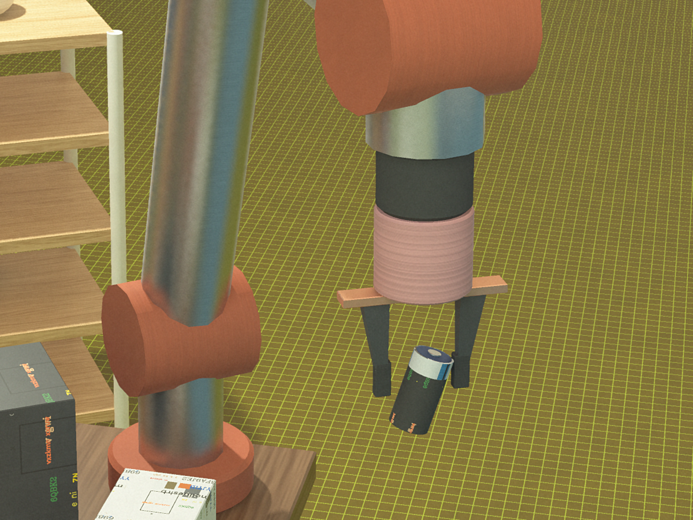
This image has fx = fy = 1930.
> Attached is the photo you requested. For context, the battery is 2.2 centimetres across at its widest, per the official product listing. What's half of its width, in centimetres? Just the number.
1.1
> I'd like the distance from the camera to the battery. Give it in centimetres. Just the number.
101.8
